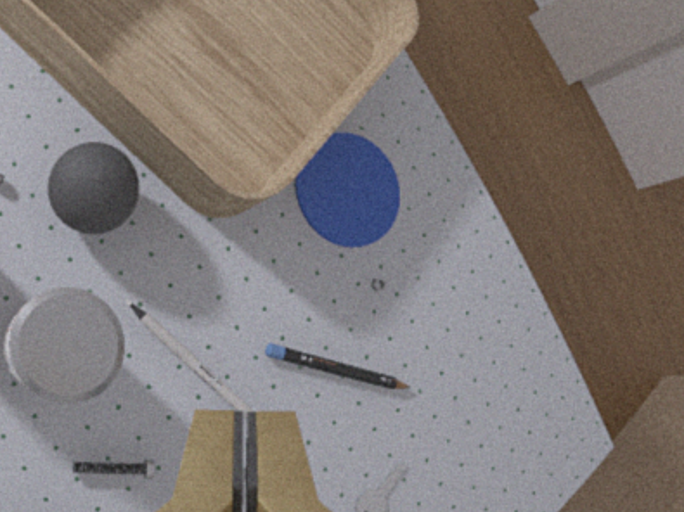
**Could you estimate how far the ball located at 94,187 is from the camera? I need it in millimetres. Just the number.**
389

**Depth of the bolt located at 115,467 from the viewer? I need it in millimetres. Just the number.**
416

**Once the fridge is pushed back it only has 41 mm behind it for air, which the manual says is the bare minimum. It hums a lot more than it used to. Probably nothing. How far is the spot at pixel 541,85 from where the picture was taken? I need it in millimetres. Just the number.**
1917

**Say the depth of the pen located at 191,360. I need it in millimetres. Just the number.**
451

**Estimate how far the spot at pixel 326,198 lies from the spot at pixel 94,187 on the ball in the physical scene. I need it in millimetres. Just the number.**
182

